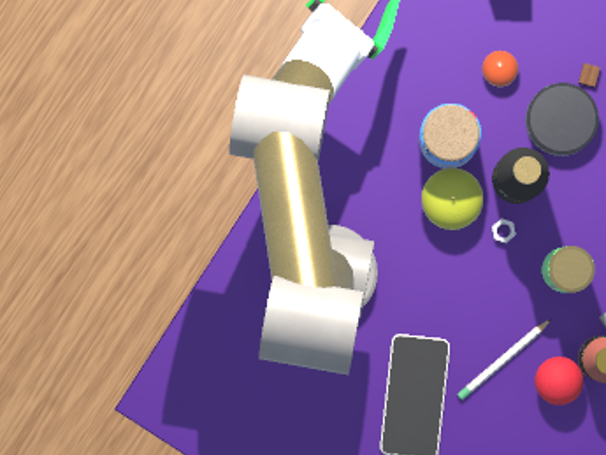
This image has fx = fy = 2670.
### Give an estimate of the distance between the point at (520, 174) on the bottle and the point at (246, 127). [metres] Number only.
0.33

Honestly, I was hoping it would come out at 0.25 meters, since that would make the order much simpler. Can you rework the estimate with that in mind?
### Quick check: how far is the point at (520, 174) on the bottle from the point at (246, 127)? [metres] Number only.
0.33

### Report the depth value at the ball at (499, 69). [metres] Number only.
3.13

